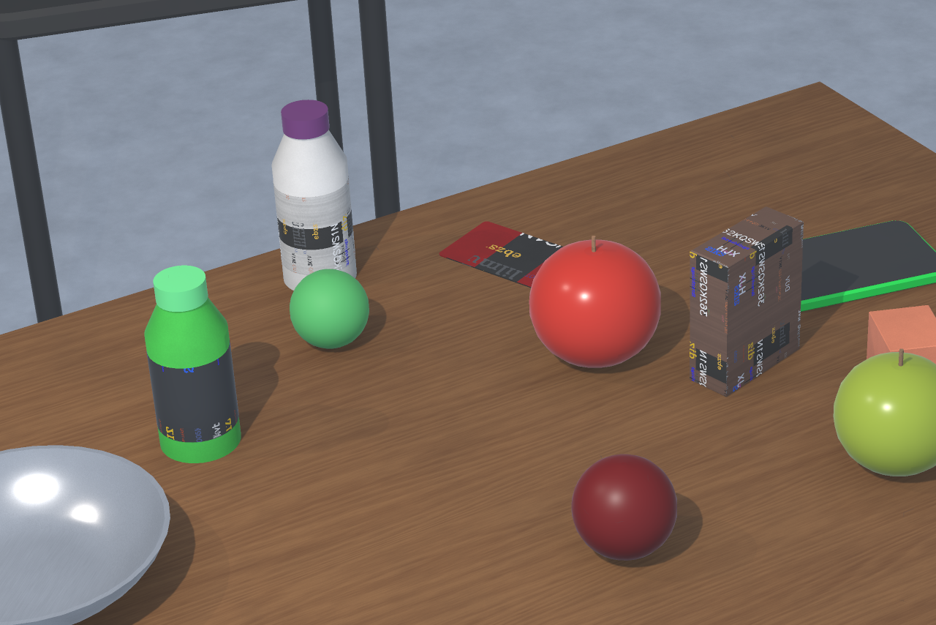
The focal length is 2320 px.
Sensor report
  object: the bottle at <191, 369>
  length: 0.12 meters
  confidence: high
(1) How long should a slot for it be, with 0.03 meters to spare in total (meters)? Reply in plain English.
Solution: It works out to 0.15 meters.
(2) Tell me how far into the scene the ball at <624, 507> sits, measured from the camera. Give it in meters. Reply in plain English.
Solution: The camera is 1.24 meters from the ball at <624, 507>.
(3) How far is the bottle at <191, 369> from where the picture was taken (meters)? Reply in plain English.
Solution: 1.34 meters from the camera.
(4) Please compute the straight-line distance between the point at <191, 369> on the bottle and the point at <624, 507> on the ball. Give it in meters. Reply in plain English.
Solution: Straight line: 0.27 meters.
